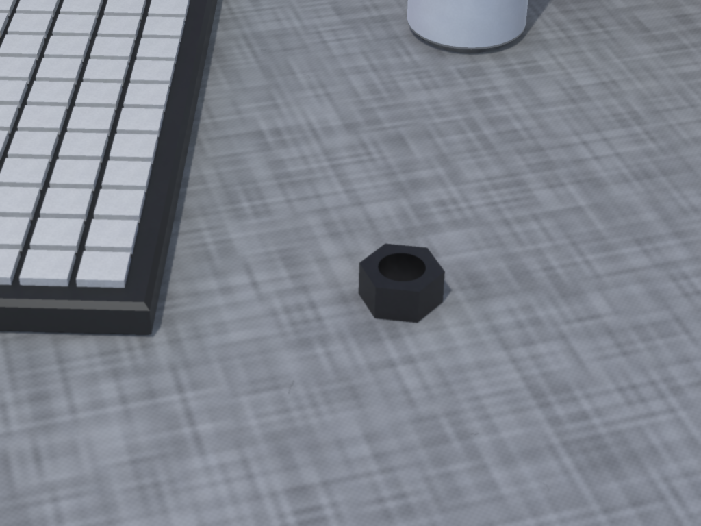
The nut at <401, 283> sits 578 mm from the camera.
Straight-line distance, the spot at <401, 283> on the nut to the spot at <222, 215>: 96 mm.
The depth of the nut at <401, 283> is 578 mm.
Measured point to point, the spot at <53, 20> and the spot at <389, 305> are 256 mm apart.
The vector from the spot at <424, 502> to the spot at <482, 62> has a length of 293 mm.
